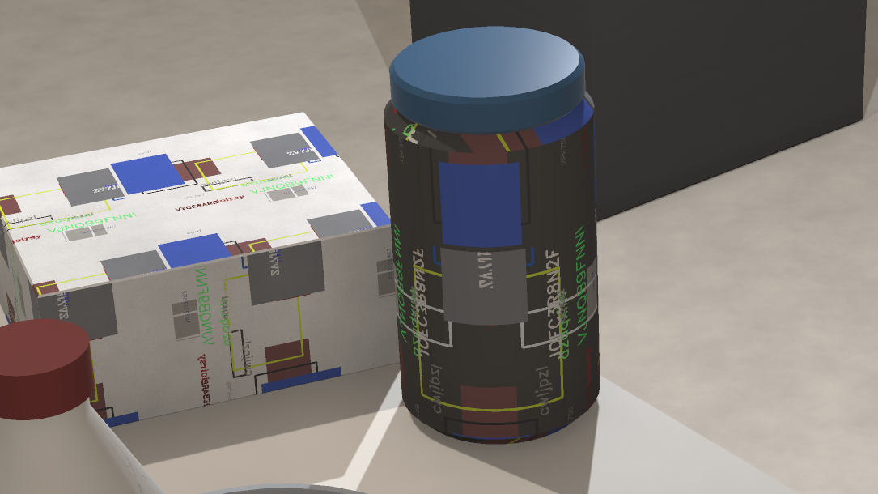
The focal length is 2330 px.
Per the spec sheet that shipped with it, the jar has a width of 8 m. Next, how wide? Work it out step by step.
8 m can't be right, so I'll go by the picture.
Distance ~ 90.2 cm
Edge pixels: (392, 237), (596, 233)
Size in the image = sqrt((596 - 392)**2 + (237 - 233)**2) = 204 px
Actual size = distance * size in the image / focal length = 90.2 * 204 / 2330 = 7.9 cm
